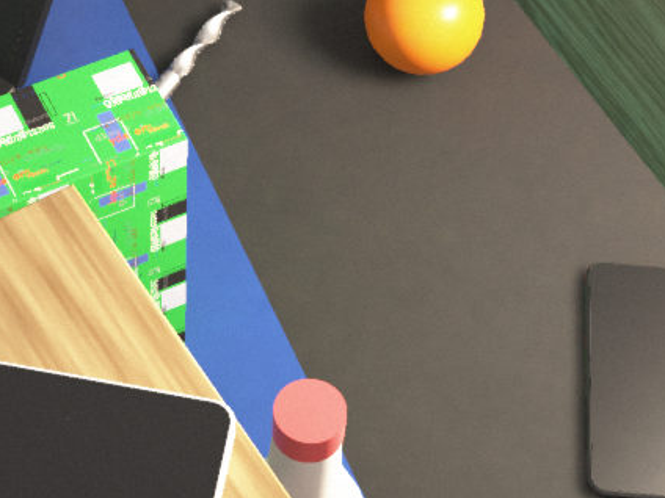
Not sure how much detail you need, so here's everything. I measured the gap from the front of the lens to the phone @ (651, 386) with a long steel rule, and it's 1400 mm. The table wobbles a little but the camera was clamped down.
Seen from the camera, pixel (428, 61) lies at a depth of 1509 mm.
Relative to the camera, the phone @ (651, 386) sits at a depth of 1400 mm.
